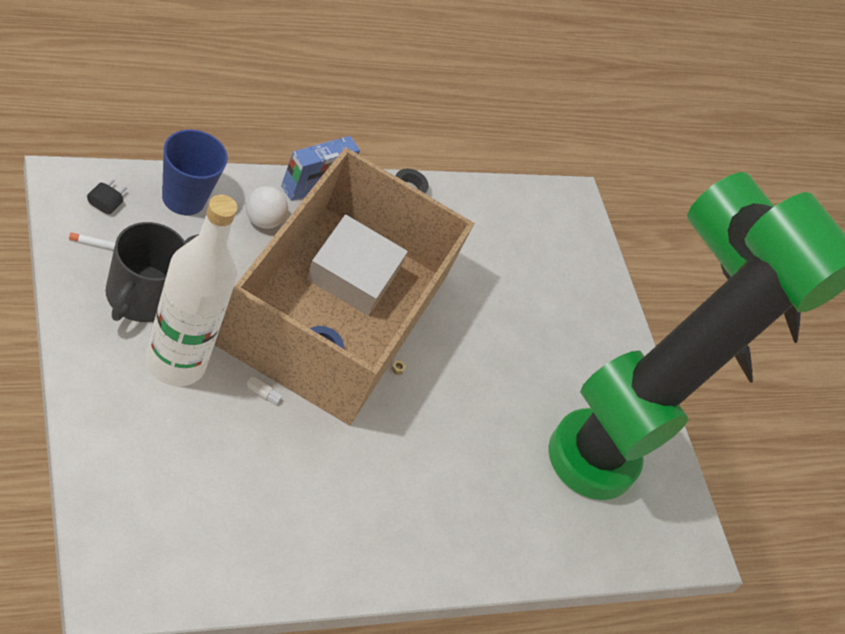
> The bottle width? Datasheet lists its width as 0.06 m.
0.06 m
